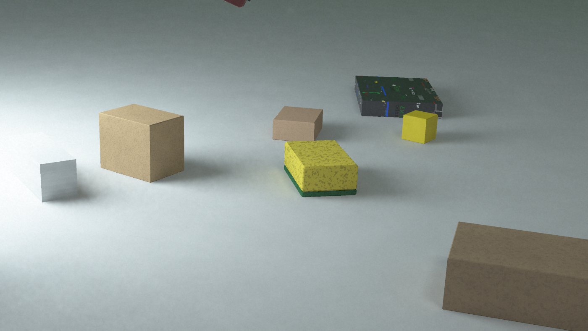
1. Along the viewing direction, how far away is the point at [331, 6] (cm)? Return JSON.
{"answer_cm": 238}
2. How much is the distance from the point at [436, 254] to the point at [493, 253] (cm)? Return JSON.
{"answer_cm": 11.3}
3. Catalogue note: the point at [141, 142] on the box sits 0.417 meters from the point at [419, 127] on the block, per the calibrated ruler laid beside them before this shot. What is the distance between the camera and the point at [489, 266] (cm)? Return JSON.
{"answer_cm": 73}
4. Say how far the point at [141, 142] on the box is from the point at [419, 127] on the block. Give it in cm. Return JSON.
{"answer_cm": 41.7}
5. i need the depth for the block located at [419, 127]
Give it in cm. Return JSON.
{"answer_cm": 122.8}
